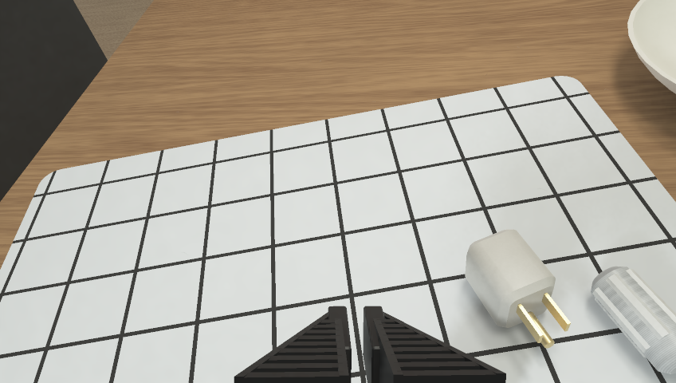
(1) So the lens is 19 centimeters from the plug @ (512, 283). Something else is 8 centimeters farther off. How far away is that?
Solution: 27 centimeters
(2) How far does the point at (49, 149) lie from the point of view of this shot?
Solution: approximately 34.9 centimeters
